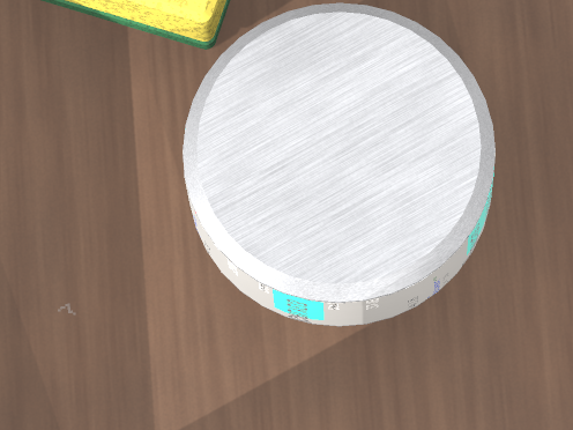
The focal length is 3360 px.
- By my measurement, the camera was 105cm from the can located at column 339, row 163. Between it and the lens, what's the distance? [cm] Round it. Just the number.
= 105
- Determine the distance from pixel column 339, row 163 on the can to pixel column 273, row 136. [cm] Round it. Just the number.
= 2
